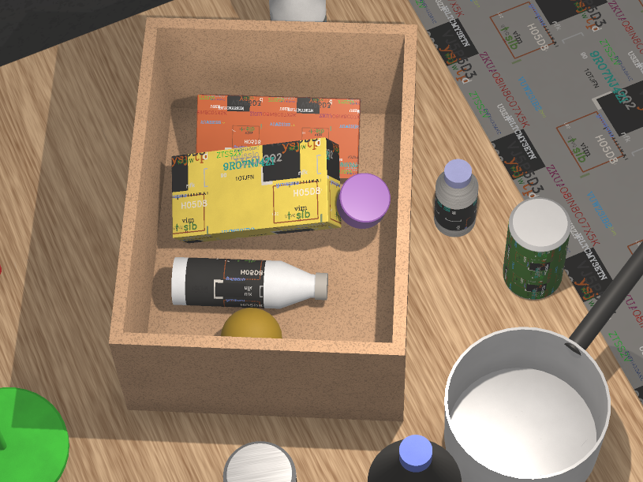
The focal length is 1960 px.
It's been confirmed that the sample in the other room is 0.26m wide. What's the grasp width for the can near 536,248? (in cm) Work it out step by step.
Distance ≈ 209.2 cm
Edge pixels: (506, 243), (566, 253)
Apparent size = √((566 − 506)² + (253 − 243)²) = 61 px
Physical size = distance × apparent size / focal length = 209.2 × 61 / 1960 = 6.5 cm
